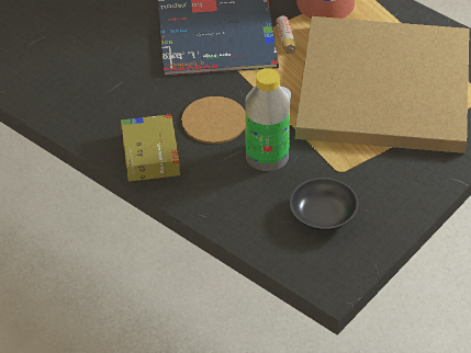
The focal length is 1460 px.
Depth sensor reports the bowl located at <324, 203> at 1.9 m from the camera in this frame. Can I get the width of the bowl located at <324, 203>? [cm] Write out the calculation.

Distance from the camera = 190.0 cm (your figure)
Opposite edges: (290, 203), (358, 203)
Apparent size = 358 - 290 = 68 px
Real size = distance from the camera · apparent size / focal length = 190.0 · 68 / 1460 = 8.8 cm
